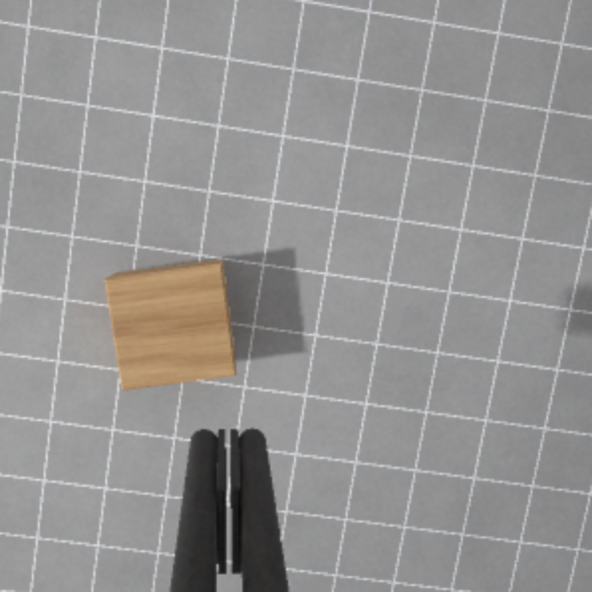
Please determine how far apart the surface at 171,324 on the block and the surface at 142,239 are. around 4 centimetres
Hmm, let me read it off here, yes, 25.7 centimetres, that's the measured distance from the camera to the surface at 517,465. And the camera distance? 25.7 centimetres
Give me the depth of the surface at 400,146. around 23.3 centimetres
